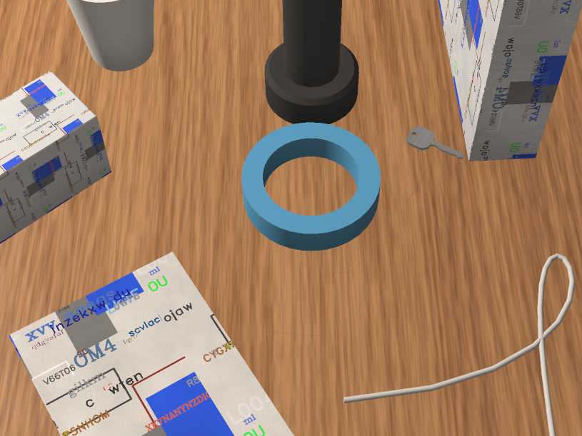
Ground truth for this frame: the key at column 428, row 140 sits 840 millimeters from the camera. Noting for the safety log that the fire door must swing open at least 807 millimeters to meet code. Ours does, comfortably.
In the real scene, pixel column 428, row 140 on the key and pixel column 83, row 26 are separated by 304 millimeters, point to point.
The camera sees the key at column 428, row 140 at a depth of 840 millimeters.
